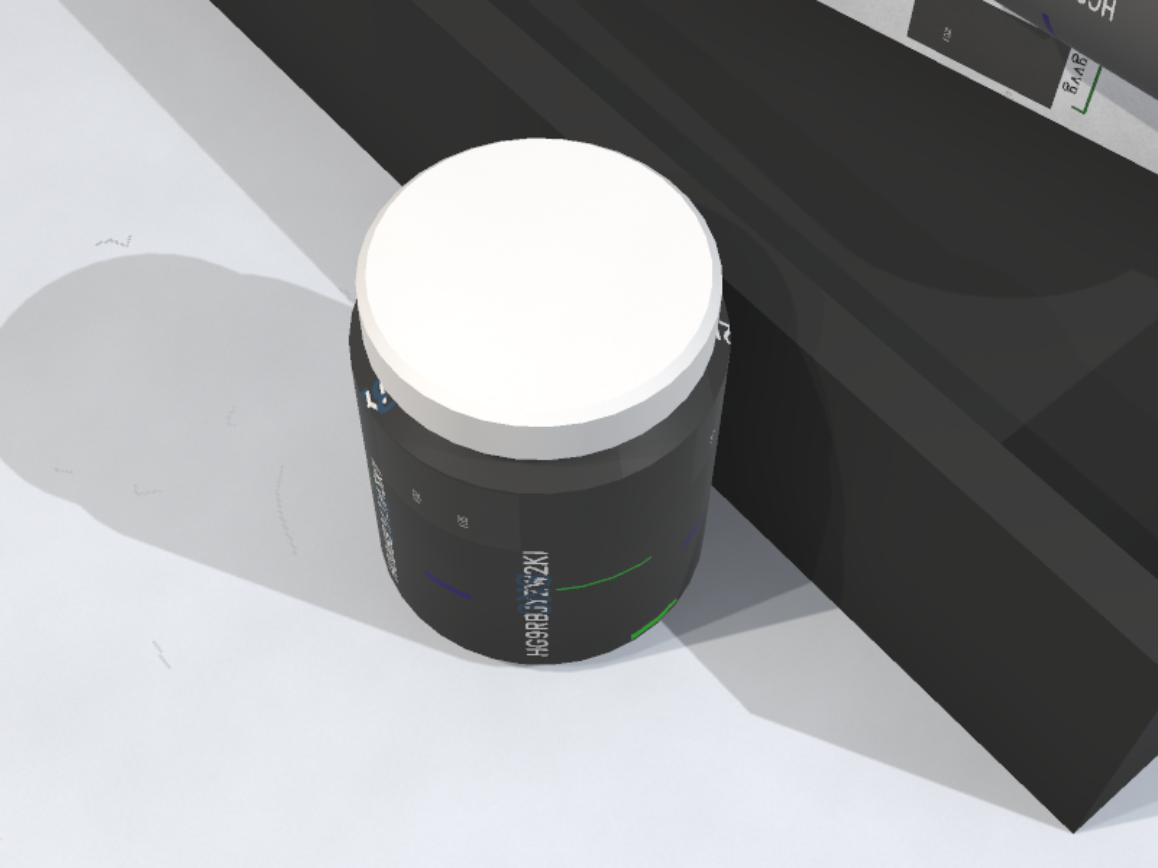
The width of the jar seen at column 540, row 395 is 2.8 inches.
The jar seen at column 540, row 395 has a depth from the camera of 12.5 inches.
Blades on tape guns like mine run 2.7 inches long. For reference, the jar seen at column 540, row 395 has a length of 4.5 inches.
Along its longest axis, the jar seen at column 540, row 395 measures 4.5 inches.
